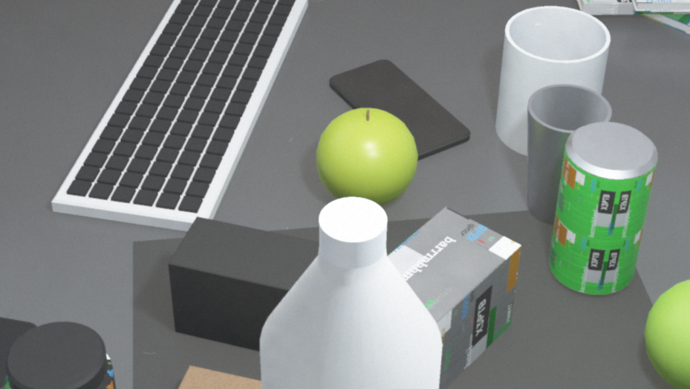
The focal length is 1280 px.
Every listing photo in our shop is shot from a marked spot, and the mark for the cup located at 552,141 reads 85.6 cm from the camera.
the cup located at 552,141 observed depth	85.6 cm
